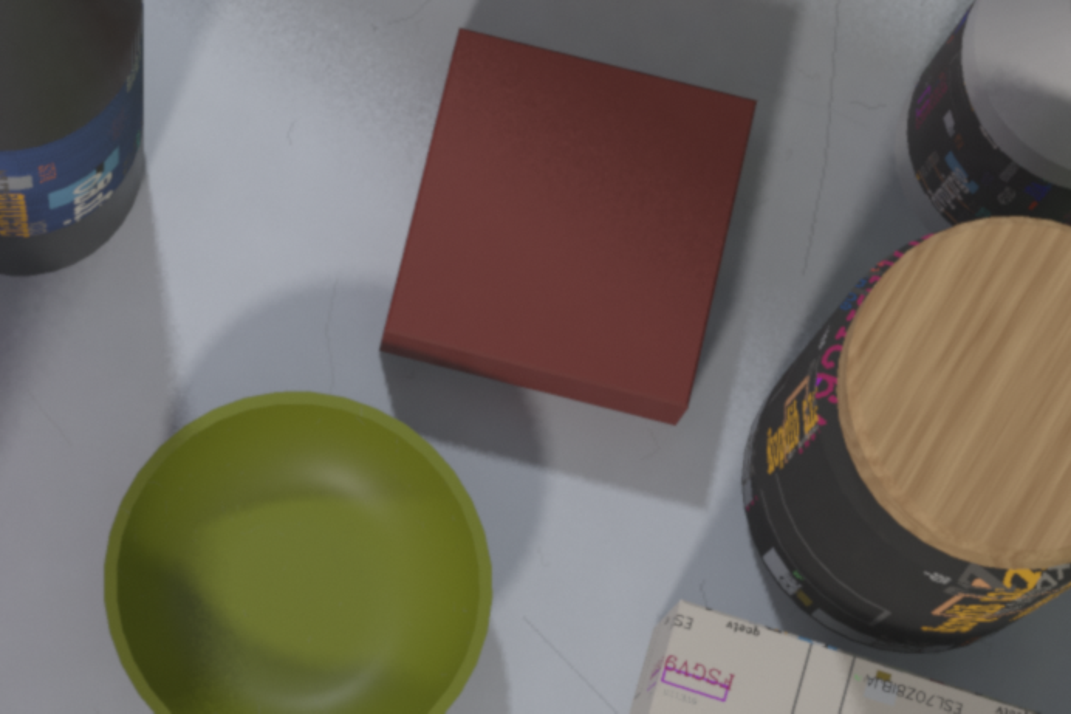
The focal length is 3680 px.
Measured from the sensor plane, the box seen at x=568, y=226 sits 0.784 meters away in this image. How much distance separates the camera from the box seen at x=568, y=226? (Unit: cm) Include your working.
Distance from the camera = 78.4 cm (from the question)
No estimate is needed, so the answer is 78.4 cm.
